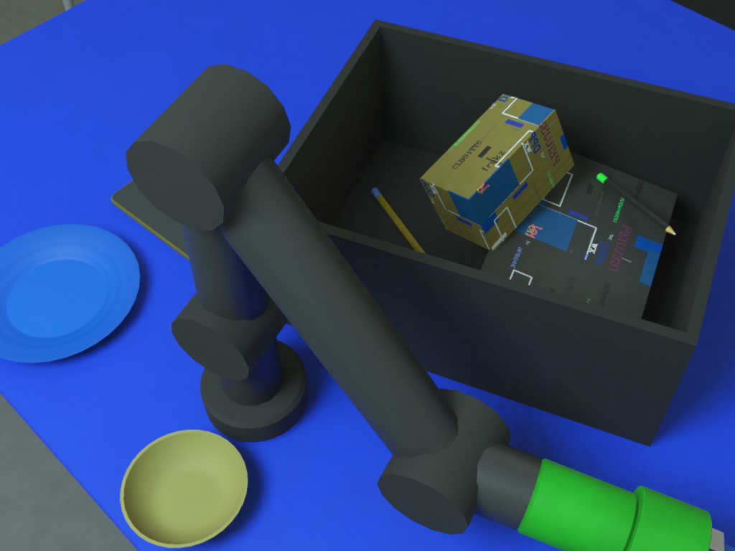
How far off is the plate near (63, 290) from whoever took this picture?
about 98.3 centimetres

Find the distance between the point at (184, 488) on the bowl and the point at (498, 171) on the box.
about 41.2 centimetres

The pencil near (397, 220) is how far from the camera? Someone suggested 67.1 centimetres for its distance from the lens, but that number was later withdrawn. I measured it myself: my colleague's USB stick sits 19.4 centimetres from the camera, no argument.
about 102.4 centimetres

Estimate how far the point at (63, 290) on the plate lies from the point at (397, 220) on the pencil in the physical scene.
about 37.2 centimetres

